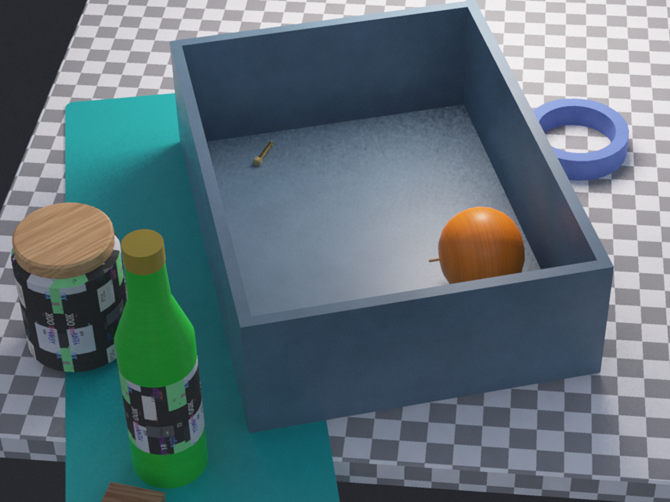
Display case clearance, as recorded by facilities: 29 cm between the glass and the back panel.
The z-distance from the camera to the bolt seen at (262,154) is 157.4 cm.
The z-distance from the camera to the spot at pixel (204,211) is 141.6 cm.
